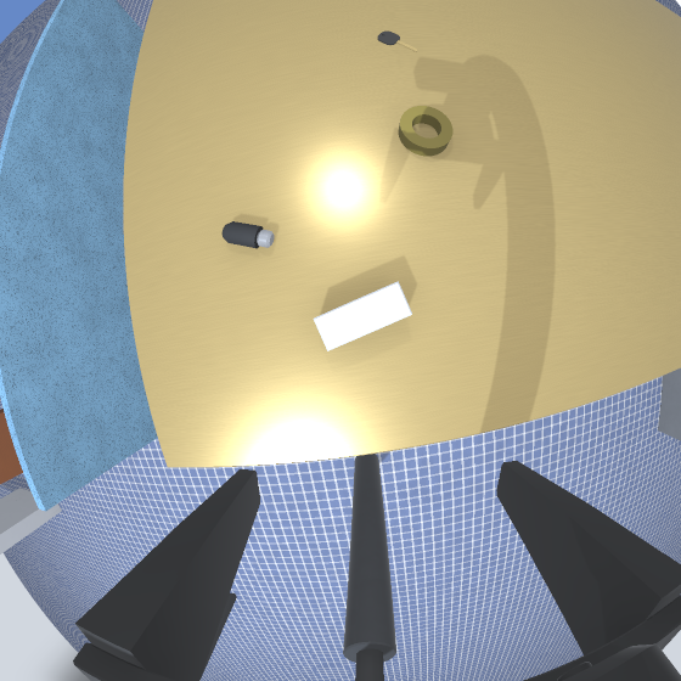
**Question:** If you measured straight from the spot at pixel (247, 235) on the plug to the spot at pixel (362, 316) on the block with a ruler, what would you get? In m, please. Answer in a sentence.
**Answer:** They're about 0.14m apart.

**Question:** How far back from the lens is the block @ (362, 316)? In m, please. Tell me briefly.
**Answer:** Somewhere near 0.276m.

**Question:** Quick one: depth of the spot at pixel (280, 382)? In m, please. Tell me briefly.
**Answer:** Depth: 0.33m.

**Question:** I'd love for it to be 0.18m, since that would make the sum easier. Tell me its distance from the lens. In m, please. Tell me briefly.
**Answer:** Somewhere near 0.33m.

